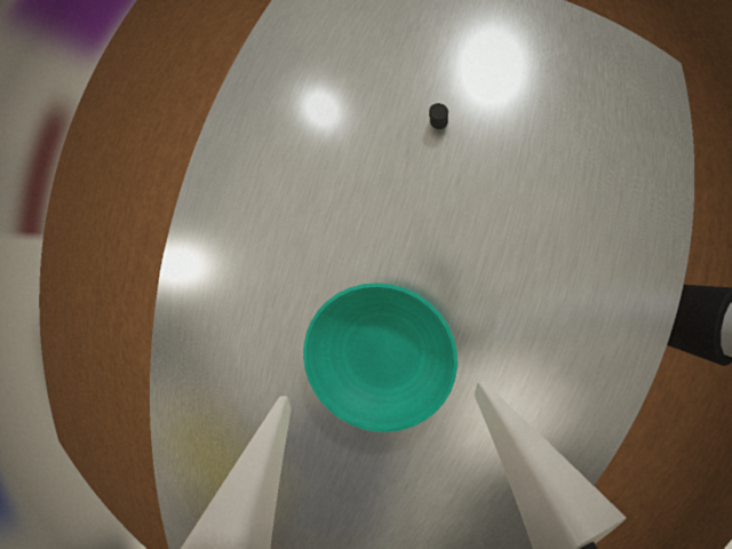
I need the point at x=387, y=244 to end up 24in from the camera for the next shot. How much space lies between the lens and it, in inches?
9.9in.

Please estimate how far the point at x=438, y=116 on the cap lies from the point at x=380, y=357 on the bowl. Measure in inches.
8.4in.

